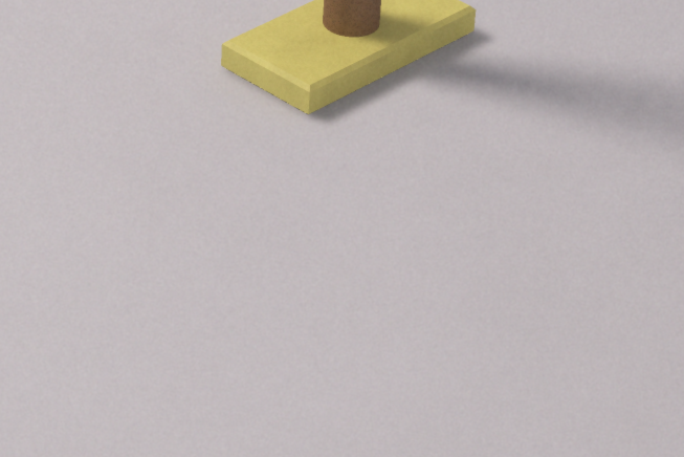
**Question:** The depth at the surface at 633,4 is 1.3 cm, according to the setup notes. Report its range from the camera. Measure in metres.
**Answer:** About 1.255 m, going by the photo. Is 1.3 cm a typo?

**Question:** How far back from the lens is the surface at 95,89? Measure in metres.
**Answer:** Roughly 1.167 m.

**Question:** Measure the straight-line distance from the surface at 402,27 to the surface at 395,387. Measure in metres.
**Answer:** Roughly 0.24 m.

